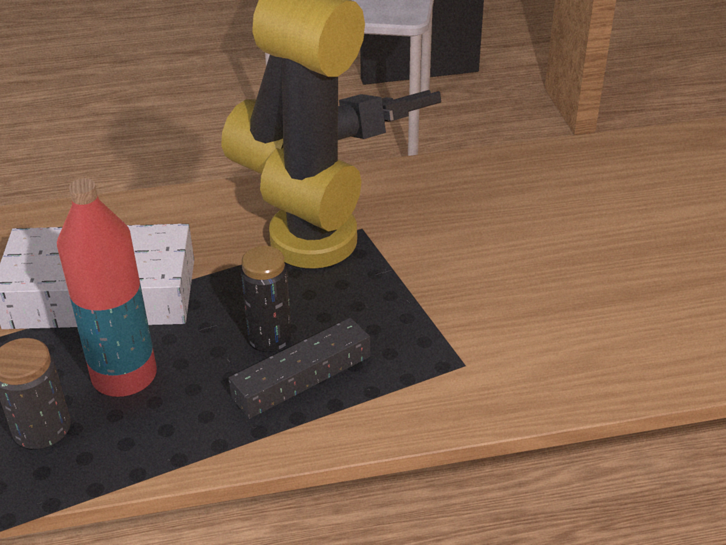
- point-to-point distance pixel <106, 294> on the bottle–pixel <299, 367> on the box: 0.27 m
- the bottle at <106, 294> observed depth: 1.29 m
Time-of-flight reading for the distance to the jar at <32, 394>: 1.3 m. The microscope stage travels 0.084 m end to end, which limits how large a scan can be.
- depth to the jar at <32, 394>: 1.3 m
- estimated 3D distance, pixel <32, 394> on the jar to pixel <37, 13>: 2.82 m
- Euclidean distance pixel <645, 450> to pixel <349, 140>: 1.35 m
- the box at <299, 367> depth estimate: 1.42 m
